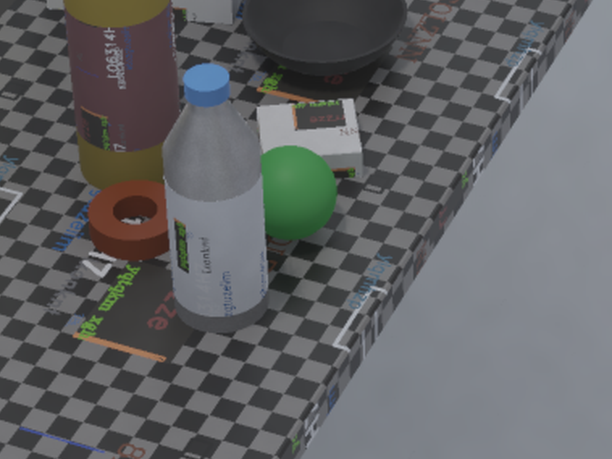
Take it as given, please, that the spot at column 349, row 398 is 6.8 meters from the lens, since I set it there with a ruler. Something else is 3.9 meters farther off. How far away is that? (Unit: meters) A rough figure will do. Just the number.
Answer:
10.7
